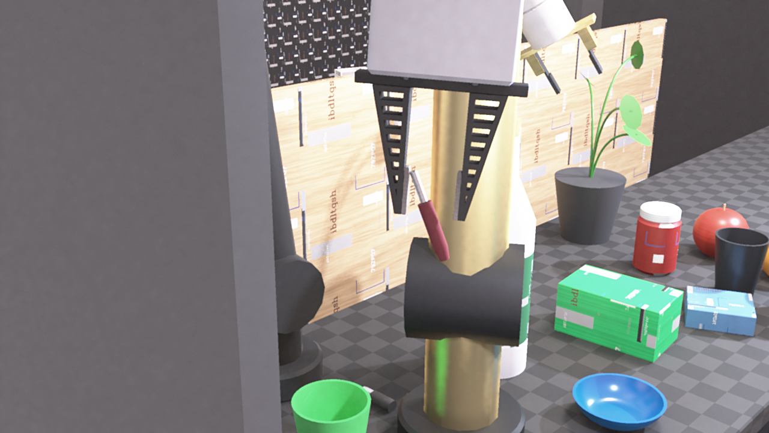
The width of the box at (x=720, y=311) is 8.6 cm.
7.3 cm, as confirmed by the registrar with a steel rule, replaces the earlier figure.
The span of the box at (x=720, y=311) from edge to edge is 7.3 cm.
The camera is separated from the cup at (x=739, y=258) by 98.4 cm.
